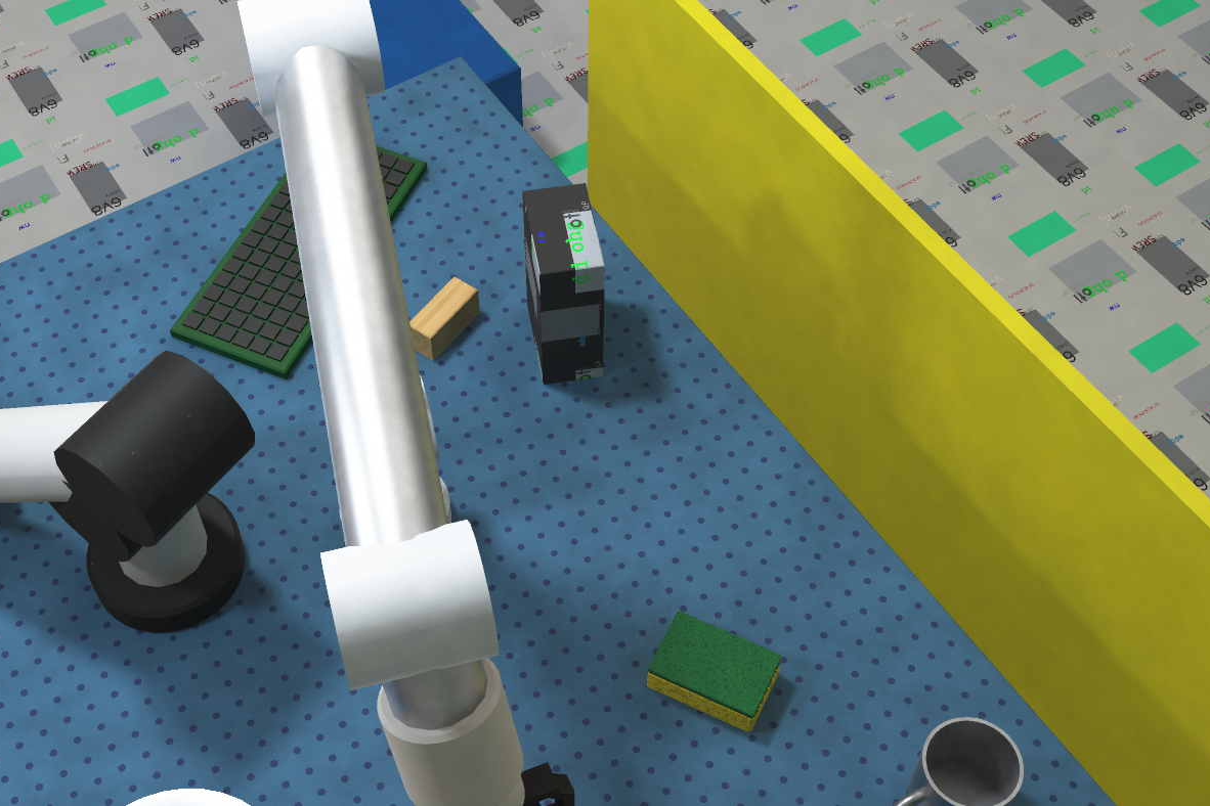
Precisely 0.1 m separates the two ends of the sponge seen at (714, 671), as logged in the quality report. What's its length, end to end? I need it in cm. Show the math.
Physical span ≈ 10.0 cm (as stated)
Answer: 10.0 cm
